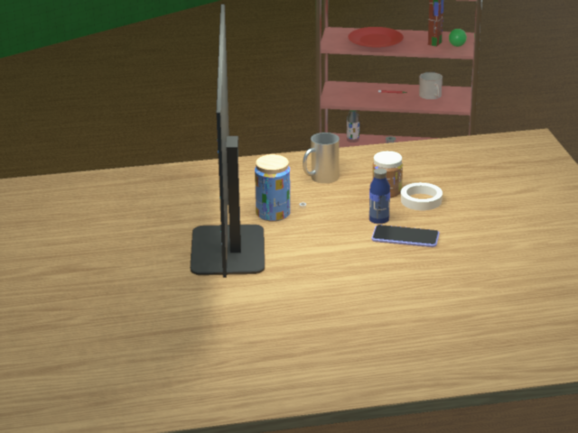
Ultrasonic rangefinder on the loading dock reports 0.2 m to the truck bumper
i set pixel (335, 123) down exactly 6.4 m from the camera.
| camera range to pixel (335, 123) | 6.4 m |
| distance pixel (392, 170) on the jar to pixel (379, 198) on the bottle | 0.15 m |
